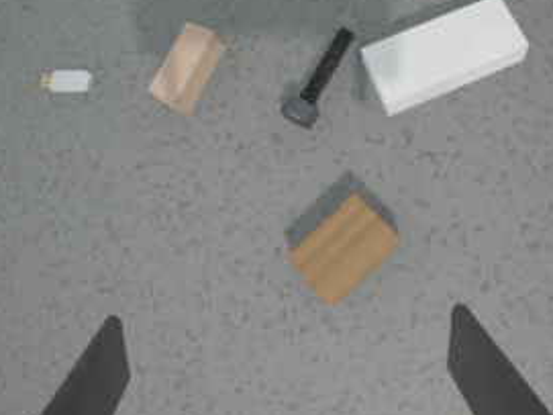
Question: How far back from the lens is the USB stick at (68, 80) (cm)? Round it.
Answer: About 39 cm.

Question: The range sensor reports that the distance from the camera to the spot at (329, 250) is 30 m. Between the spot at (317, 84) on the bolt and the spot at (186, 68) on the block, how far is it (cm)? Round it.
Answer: About 9 cm.

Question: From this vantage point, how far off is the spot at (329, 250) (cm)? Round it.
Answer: 30 m can't be right. It looks like about 30 cm.

